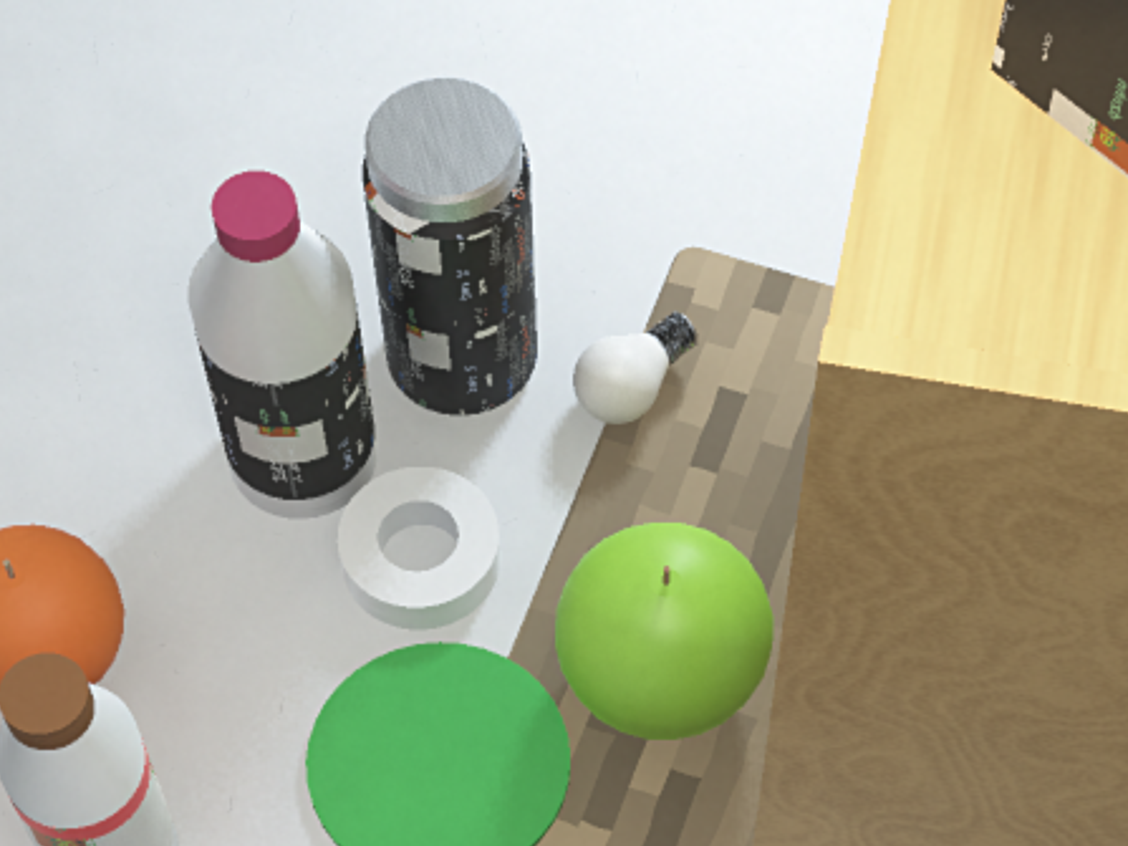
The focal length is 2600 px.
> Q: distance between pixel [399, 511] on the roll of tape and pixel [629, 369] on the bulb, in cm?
11 cm.
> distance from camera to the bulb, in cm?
104 cm.
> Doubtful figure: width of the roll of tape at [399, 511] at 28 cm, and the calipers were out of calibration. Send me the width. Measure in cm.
6 cm.
